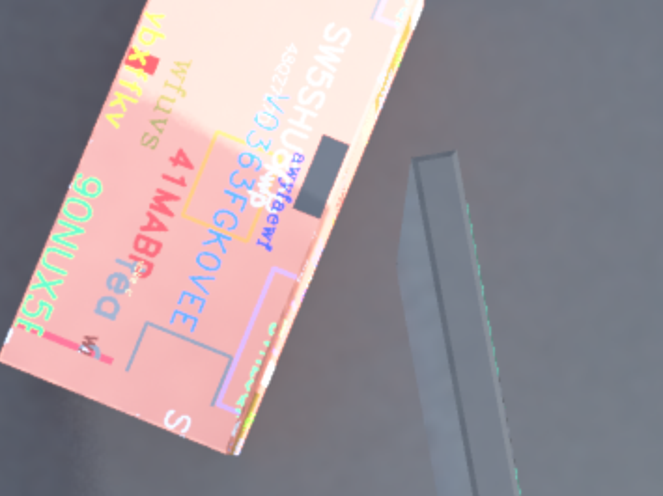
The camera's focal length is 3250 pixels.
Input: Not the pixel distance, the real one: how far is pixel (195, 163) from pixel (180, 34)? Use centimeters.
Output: 4 cm
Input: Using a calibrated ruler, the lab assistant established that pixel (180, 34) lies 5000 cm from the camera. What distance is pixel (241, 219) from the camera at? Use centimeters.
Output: 88 cm
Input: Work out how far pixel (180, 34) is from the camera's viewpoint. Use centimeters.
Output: It looks closer to 88 cm, so I'd double-check that 5000 cm.
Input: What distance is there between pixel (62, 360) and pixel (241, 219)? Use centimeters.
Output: 6 cm
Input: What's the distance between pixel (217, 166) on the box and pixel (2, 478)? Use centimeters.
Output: 13 cm
